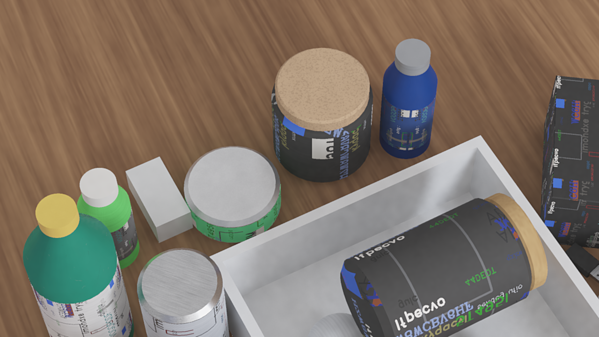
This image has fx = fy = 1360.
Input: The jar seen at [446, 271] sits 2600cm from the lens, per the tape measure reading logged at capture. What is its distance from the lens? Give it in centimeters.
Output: About 102.8cm, going by the photo. Is 2600cm a typo?
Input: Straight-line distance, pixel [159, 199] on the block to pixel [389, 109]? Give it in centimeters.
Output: approximately 21.7cm
